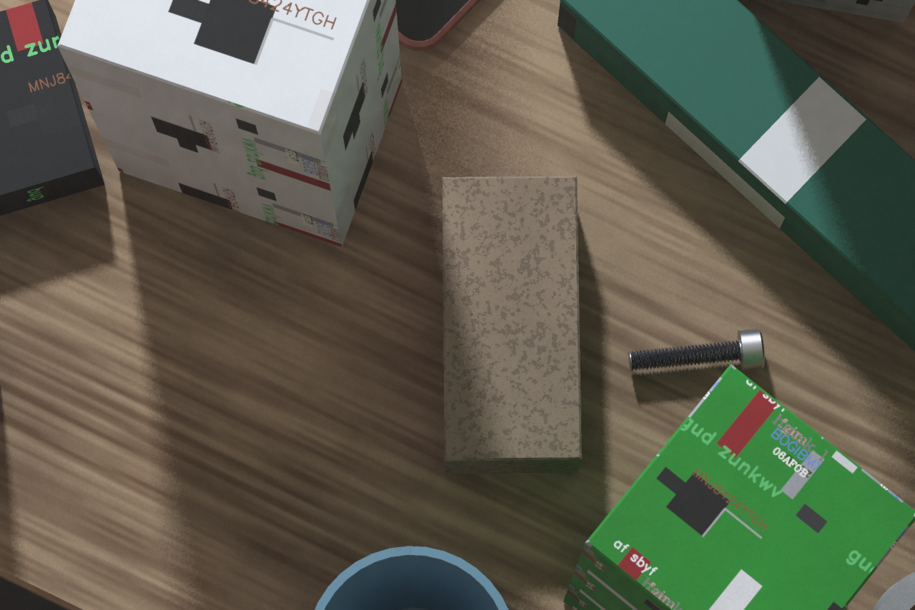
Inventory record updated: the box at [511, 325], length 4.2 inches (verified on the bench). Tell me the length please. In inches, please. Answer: 4.2 inches
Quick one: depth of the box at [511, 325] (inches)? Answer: about 40.5 inches
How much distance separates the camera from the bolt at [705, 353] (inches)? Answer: about 41.4 inches
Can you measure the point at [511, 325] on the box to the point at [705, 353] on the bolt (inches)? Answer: about 3 inches
